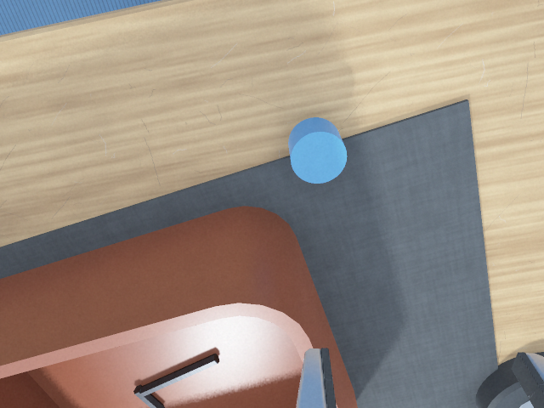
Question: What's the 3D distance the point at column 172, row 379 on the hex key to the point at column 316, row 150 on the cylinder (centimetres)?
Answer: approx 21.9 cm

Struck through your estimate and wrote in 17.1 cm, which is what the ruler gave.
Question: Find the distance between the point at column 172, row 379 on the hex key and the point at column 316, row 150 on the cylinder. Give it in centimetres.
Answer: That's given as 17.1 cm.

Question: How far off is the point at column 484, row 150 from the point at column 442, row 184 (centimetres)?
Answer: 2.4 cm

